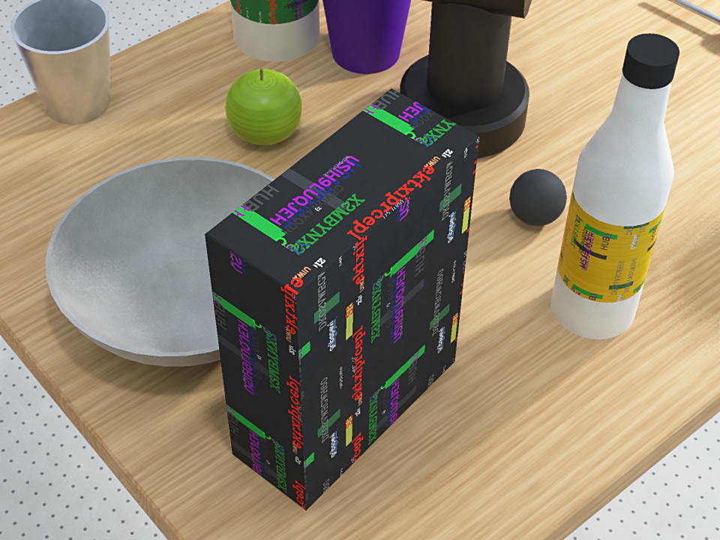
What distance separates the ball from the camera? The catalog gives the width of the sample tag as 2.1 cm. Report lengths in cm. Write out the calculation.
Physical size ≈ 4.2 cm
Edges: (517, 217), (558, 177)
Size in pixels = √((558 - 517)² + (217 - 177)²) = 57 px
Focal length ≈ 1230 px
Distance = focal length × physical size / size in pixels = 1230 × 4.2 / 57 = 90.6 cm
